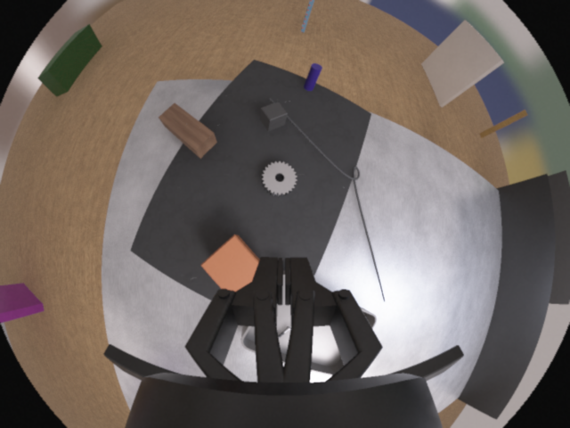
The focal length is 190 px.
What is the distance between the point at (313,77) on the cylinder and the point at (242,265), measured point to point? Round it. approx 12 inches
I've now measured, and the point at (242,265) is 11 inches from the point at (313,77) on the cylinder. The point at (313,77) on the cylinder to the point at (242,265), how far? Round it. Based on your figure, 11 inches.
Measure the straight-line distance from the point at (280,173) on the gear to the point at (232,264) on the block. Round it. I get 5 inches.
